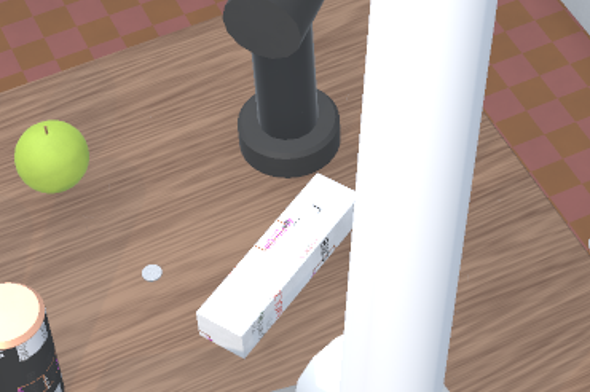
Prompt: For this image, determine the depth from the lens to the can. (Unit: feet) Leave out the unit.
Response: 4.8

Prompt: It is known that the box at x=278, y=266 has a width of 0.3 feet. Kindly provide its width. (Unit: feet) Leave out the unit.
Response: 0.3

